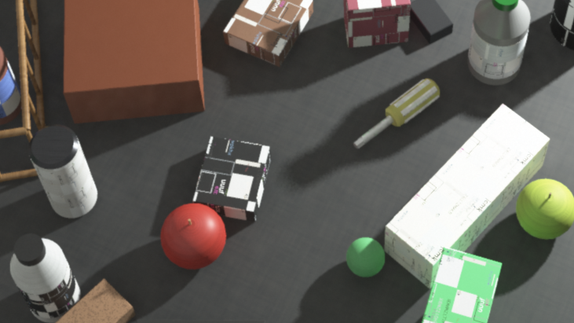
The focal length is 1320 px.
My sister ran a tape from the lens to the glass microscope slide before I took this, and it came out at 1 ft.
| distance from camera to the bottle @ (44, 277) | 4 ft |
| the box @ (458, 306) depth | 4 ft |
